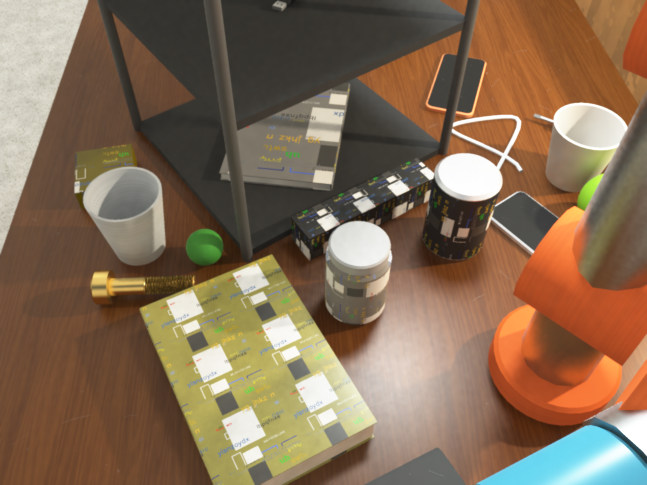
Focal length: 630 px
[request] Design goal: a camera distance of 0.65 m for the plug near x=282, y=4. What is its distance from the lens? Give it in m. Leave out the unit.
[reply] 0.72
